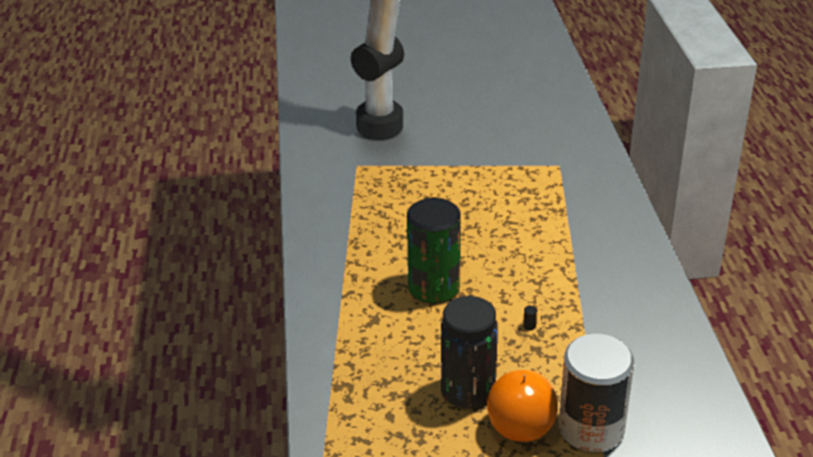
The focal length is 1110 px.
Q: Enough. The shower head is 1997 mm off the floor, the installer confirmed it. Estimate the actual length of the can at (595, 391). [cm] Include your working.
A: Depth ~ 118.1 cm
Endpoints: (591, 451), (601, 334)
Apparent span = sqrt((601 - 591)**2 + (451 - 334)**2) = 117 px
Actual span = depth * apparent span / focal length = 118.1 * 117 / 1110 = 12.4 cm
